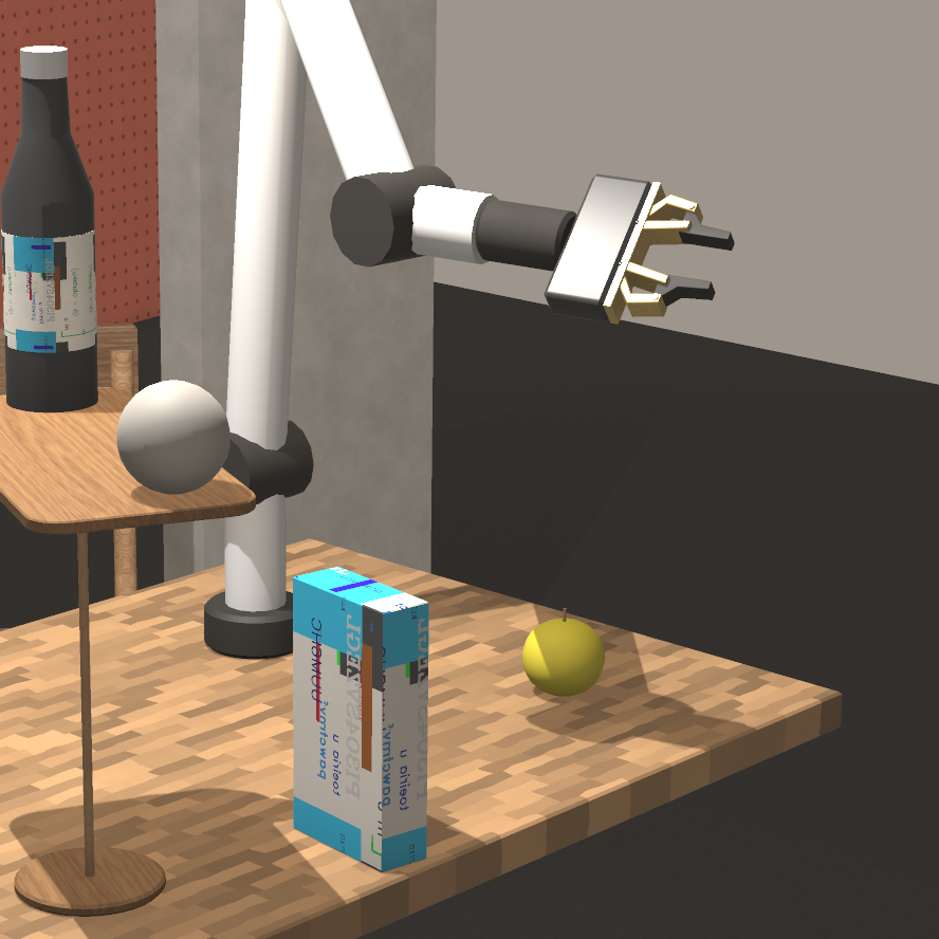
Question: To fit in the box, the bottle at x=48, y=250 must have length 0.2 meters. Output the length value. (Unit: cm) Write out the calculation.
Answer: Depth ≈ 195.3 cm
Edge pixels: (43, 45), (52, 411)
Apparent span = sqrt((52 - 43)^2 + (411 - 45)^2) = 366 px
Focal length ≈ 3060 px
Actual span = depth * apparent span / focal length = 195.3 * 366 / 3060 = 23.4 cm
